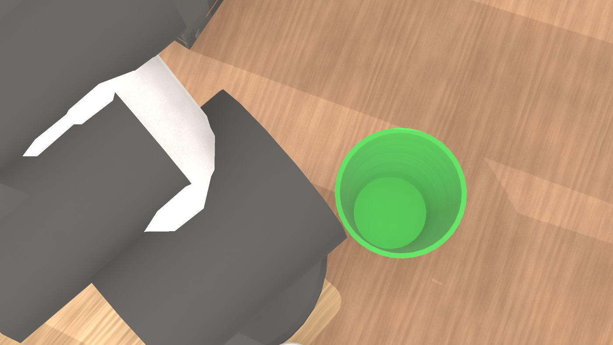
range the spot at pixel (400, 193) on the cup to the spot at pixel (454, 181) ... 8.7cm
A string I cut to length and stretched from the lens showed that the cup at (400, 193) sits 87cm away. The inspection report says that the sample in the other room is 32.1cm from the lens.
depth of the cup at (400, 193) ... 87cm
